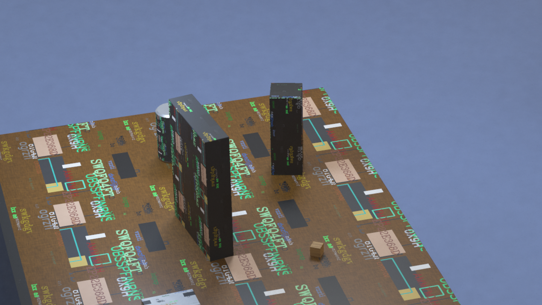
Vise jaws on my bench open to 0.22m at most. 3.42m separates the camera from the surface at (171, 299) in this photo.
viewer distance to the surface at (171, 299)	3.42m.
